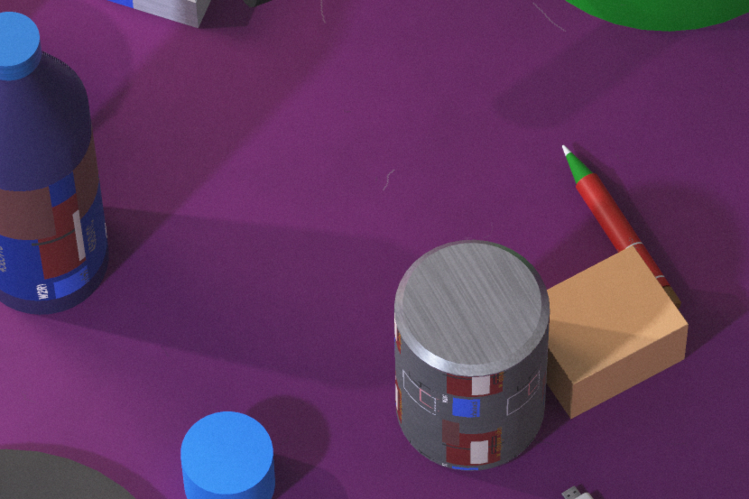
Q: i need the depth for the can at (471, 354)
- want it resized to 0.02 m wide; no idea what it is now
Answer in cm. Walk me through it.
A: Actual span ≈ 7.2 cm
Opposite edges: (395, 355), (547, 355)
Span in the image = 547 - 395 = 152 px
Focal length ≈ 4260 px
Depth = focal length * actual span / span in the image = 4260 * 7.2 / 152 = 201.8 cm
